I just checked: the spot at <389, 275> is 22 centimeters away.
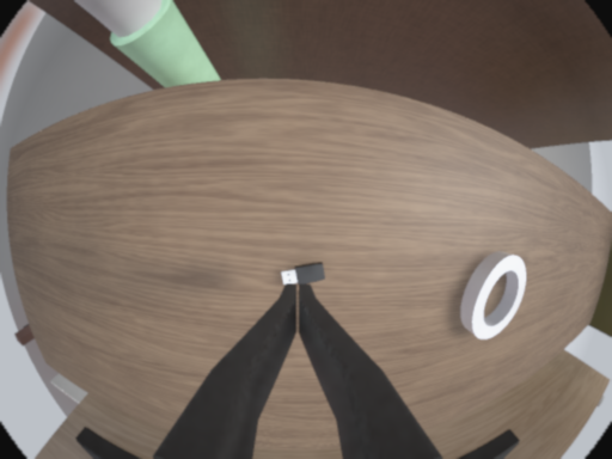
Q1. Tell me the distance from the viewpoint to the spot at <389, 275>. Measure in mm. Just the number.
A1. 220

